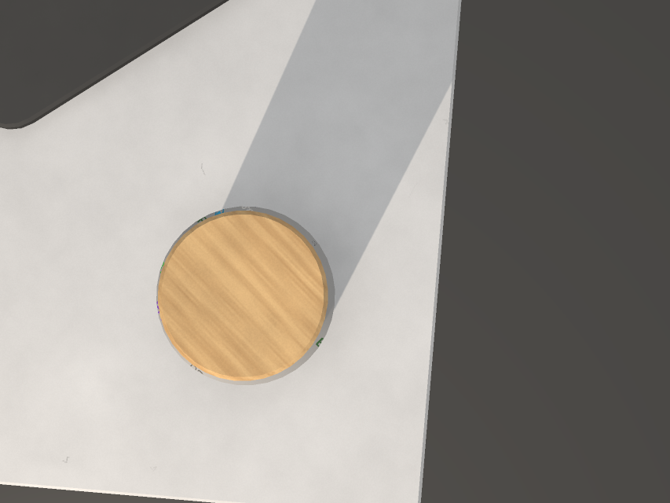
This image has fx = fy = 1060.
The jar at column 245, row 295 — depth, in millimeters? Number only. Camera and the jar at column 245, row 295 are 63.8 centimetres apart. 638
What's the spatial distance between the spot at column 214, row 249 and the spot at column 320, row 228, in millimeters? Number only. 206
